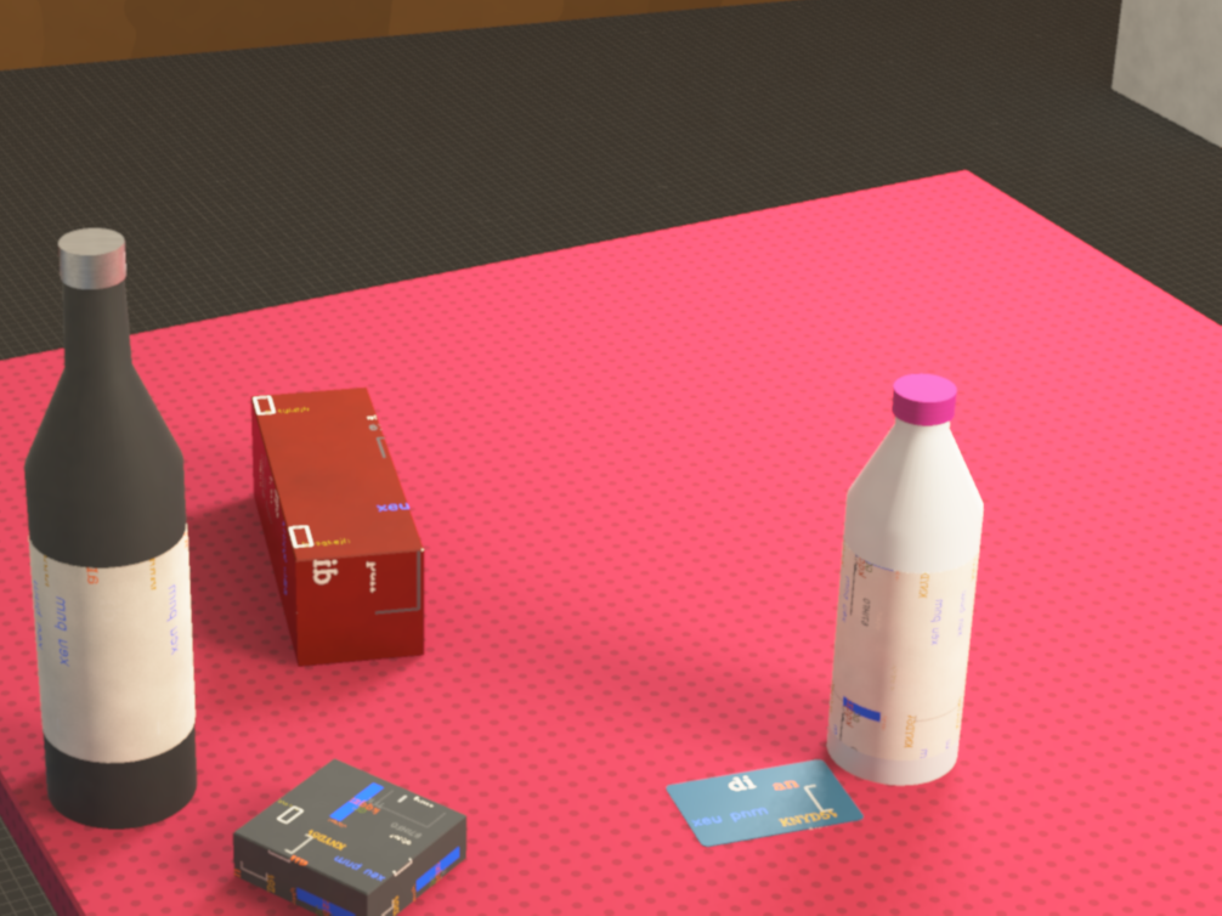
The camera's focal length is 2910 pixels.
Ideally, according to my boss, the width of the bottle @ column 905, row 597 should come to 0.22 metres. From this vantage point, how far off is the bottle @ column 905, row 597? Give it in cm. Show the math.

Actual span ≈ 6.5 cm
Edges: (841, 573), (974, 585)
Span in pixels = sqrt((974 - 841)^2 + (585 - 573)^2) = 134 px
Depth = focal length * actual span / span in pixels = 2910 * 6.5 / 134 = 141.2 cm
